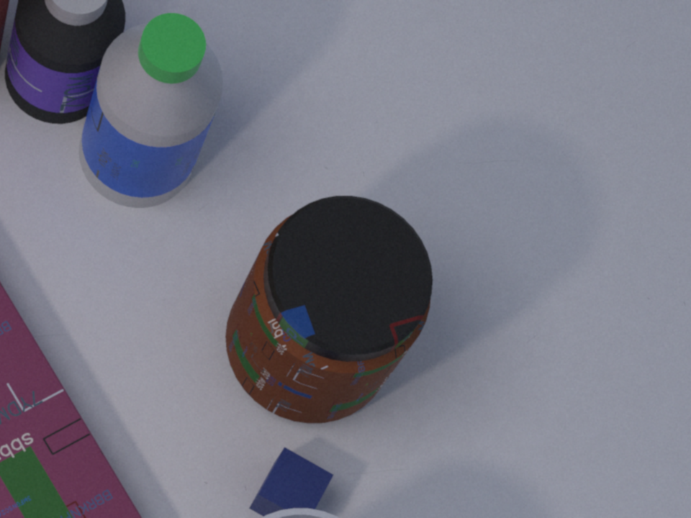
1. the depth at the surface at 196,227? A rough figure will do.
It's roughly 132 cm from the lens.
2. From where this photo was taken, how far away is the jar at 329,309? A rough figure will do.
120 cm or so.
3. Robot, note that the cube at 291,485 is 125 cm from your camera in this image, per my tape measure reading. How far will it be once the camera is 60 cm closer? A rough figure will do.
That would be 65 cm.
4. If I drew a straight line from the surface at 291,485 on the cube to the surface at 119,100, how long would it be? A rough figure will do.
I get 20 cm.
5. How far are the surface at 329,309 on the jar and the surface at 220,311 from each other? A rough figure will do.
It comes to 12 cm.
